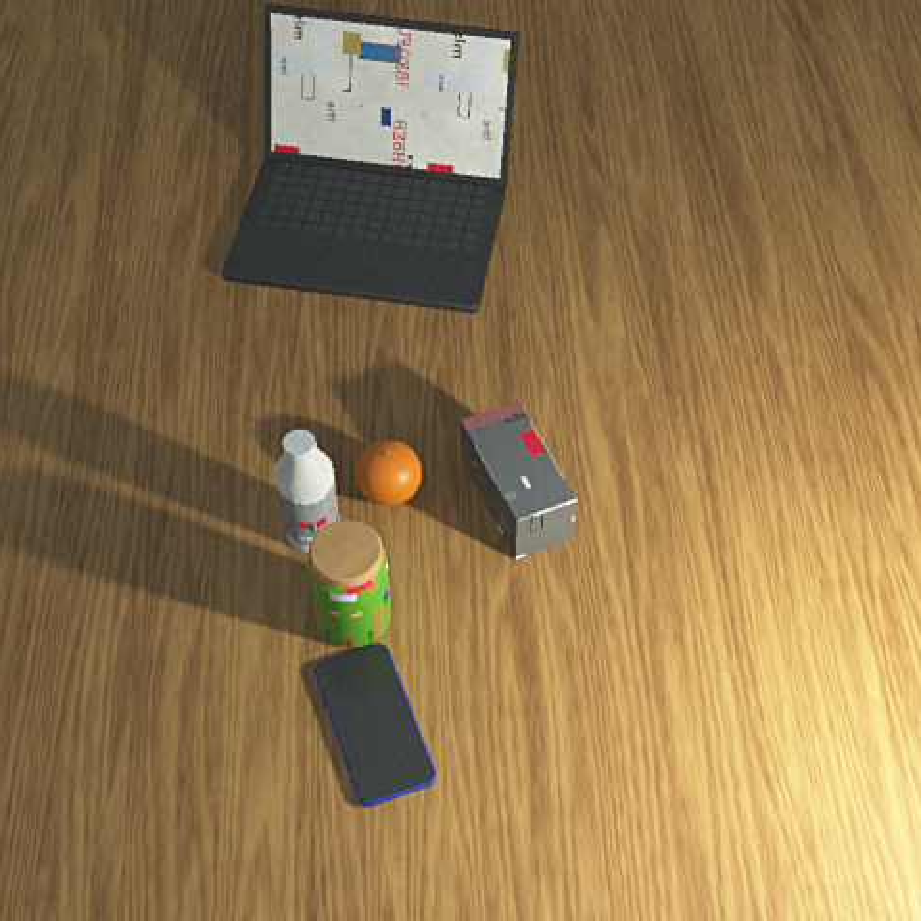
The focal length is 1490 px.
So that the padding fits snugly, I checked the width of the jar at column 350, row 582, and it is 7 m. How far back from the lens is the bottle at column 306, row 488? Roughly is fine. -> 142cm
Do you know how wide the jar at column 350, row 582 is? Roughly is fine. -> That 7 m doesn't fit this picture. I'd estimate 7cm.
